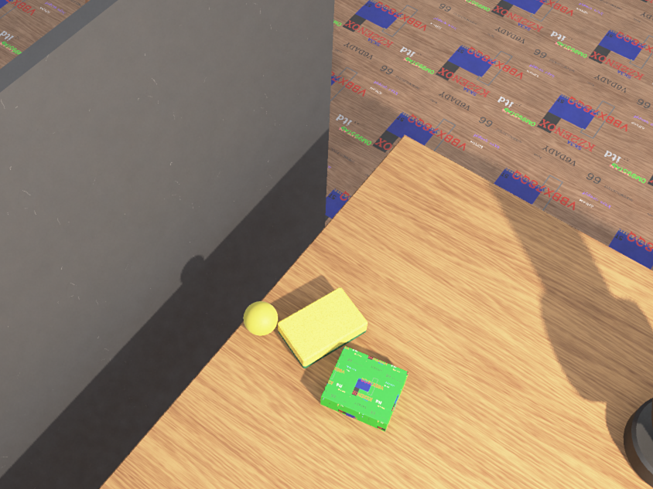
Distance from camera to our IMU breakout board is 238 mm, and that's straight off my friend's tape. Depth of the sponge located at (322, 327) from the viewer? The depth is 977 mm.
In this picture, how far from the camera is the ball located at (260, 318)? That's 966 mm.
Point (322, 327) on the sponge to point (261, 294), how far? Around 489 mm.
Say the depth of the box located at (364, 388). That's 935 mm.
